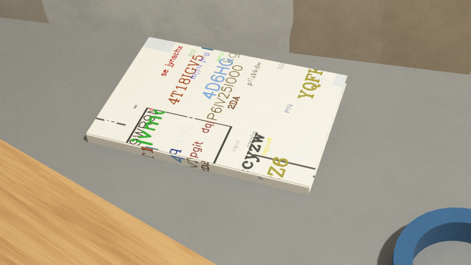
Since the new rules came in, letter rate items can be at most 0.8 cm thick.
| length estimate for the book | 20 cm |
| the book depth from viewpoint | 61.7 cm |
